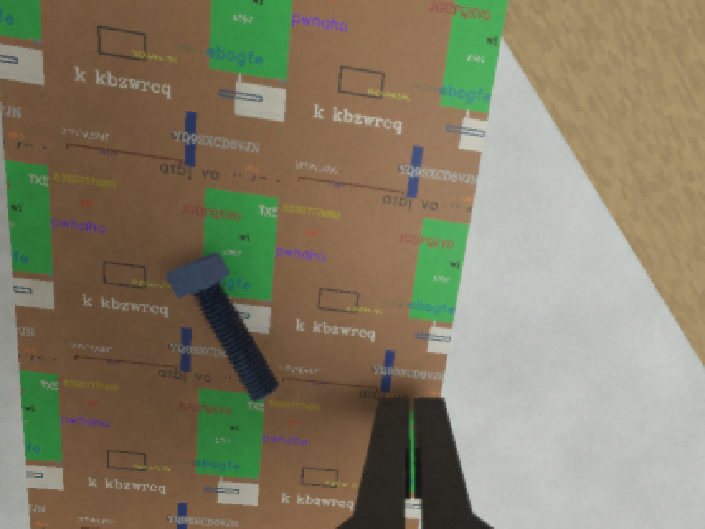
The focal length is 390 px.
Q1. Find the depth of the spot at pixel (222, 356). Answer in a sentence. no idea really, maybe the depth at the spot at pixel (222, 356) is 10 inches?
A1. The spot at pixel (222, 356) sits 5.6 inches from the camera.

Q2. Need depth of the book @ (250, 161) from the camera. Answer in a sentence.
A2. The distance between the lens and the book @ (250, 161) is 5 inches.

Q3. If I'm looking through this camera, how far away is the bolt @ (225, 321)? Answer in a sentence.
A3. The range from the camera to the bolt @ (225, 321) is 5 inches.

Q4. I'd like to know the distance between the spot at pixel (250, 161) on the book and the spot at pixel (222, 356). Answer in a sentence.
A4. The Euclidean distance from the spot at pixel (250, 161) on the book to the spot at pixel (222, 356) measures 2.6 inches.

